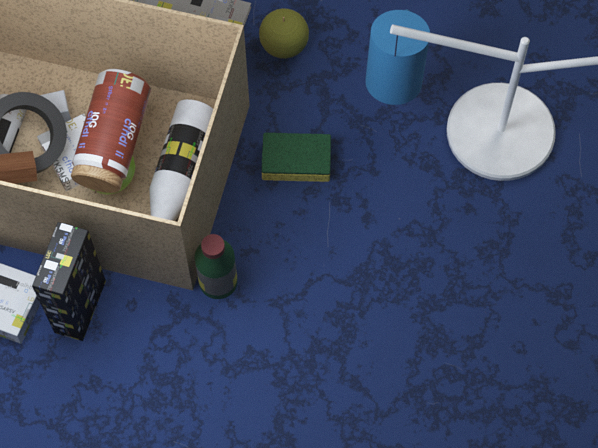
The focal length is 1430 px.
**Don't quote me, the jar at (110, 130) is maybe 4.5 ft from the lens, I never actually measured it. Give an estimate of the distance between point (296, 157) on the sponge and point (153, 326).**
about 1 ft

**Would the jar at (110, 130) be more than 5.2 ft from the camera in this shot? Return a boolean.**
true

